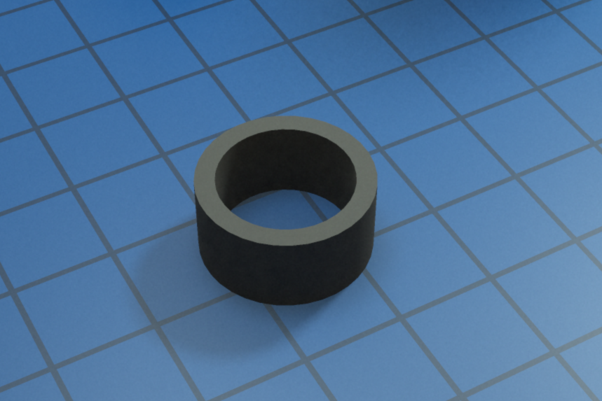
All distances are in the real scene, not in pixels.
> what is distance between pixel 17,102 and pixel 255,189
Looks like 17 cm.
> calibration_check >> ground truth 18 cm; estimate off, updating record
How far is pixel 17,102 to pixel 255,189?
It comes to 18 cm.
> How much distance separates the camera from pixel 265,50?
89.5 cm from the camera.
